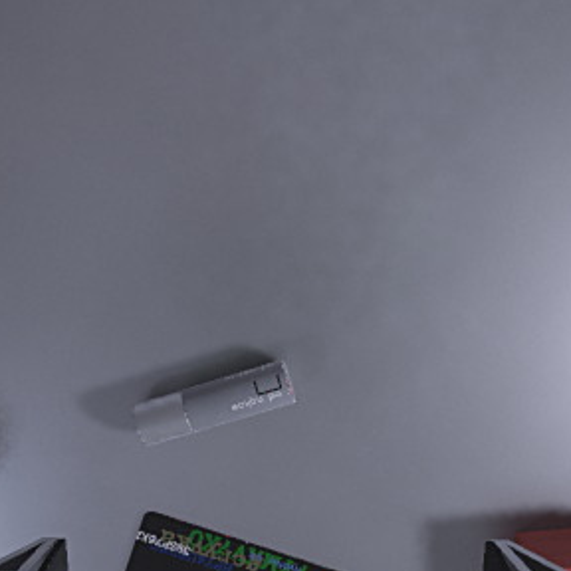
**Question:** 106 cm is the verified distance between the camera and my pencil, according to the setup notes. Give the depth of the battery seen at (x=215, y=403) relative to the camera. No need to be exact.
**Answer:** about 20 cm

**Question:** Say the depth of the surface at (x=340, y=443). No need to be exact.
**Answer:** about 22 cm

